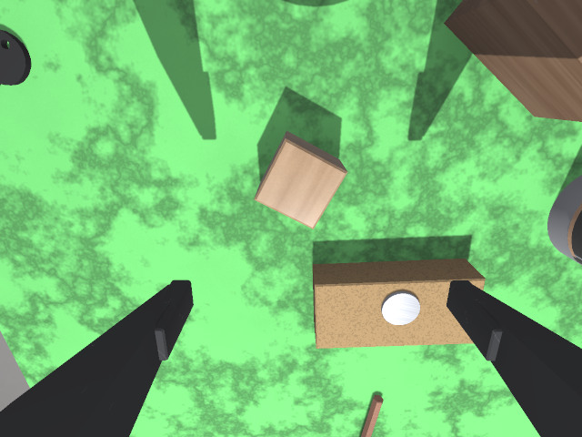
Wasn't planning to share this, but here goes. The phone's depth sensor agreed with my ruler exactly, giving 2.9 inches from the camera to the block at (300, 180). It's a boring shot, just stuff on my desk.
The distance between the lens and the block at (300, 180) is 2.9 inches.
